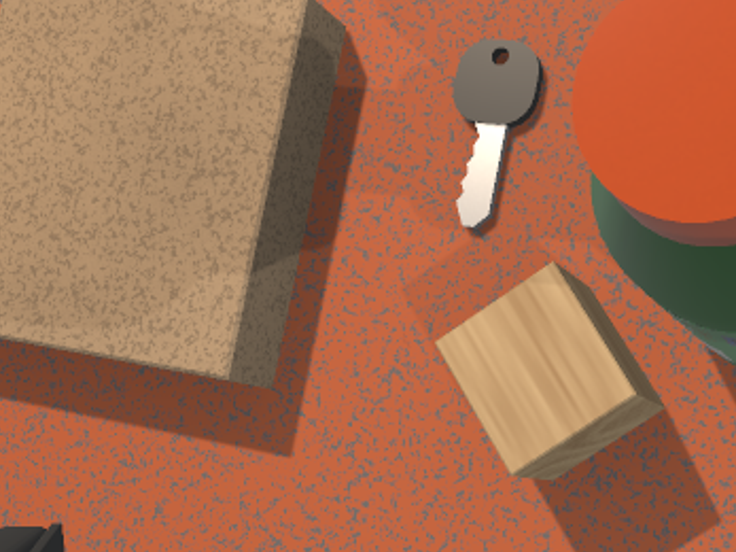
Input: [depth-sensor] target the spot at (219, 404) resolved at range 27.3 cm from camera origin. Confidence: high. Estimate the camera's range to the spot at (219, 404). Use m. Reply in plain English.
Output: Seen from the camera, the spot at (219, 404) lies at a depth of 0.273 m.
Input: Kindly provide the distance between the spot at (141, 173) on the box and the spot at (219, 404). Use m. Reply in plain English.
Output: A straight line from the spot at (141, 173) on the box to the spot at (219, 404) would be 0.052 m long.
